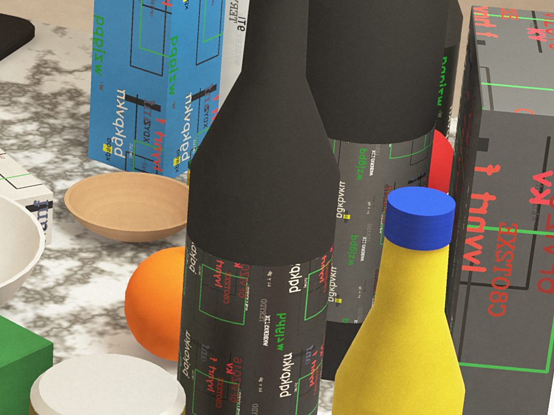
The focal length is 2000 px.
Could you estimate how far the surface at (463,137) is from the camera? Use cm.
117.9
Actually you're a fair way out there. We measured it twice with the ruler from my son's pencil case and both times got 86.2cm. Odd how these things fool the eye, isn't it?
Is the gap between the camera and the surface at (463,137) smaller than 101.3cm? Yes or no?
yes
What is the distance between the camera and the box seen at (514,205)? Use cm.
79.2
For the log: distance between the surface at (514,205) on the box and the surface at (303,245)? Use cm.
10.9
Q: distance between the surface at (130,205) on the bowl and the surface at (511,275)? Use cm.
26.6
